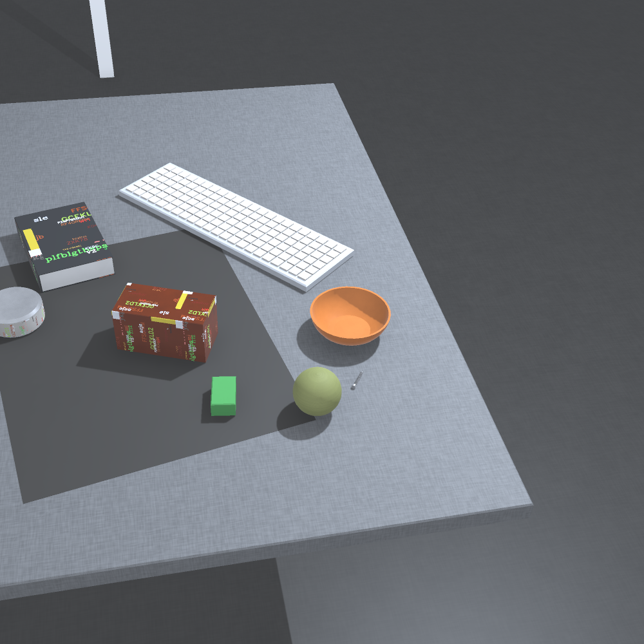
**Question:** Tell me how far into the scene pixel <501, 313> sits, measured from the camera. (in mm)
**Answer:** 2477mm.

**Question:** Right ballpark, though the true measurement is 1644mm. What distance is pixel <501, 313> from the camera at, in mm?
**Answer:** 1644mm.

